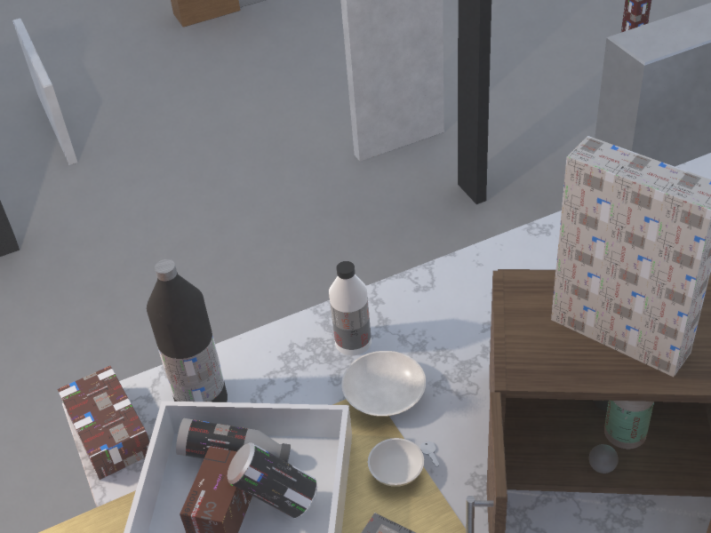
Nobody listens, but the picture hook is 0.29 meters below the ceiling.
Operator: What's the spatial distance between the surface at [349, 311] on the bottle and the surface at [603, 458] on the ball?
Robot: 0.47 meters.
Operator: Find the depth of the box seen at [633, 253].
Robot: 1.25 meters.
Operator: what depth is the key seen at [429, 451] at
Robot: 1.56 meters.
